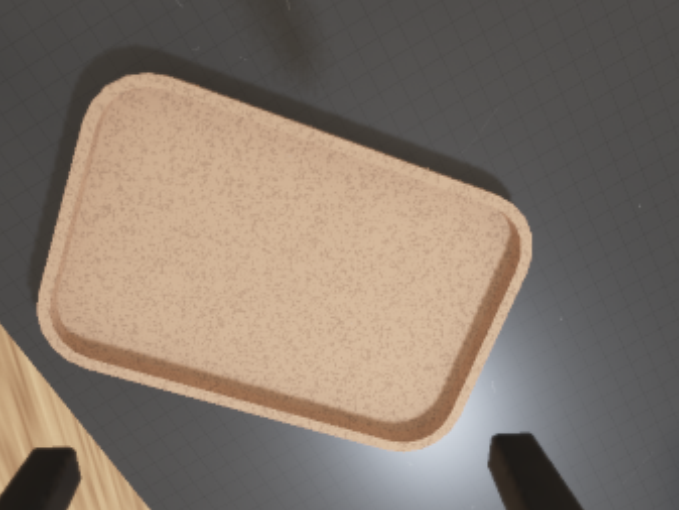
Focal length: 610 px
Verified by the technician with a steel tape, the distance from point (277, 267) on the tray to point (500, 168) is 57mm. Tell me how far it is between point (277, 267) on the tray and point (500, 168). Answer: 57mm
